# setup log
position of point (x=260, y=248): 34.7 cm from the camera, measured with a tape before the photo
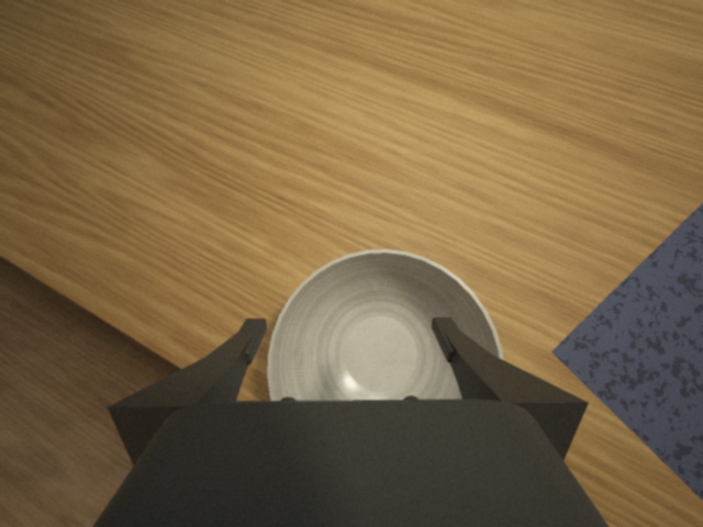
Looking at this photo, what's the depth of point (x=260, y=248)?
34.7 cm.

